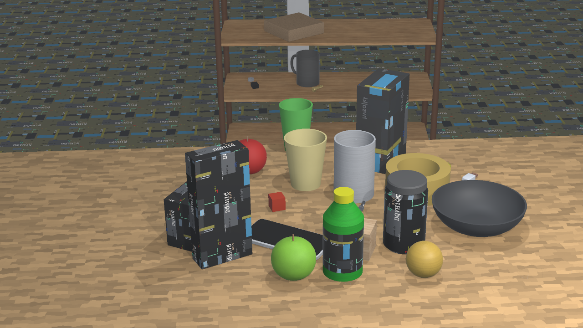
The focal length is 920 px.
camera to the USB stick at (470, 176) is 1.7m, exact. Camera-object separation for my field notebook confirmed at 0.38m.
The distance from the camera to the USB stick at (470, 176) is 1.7m.
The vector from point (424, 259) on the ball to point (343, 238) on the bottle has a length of 0.13m.
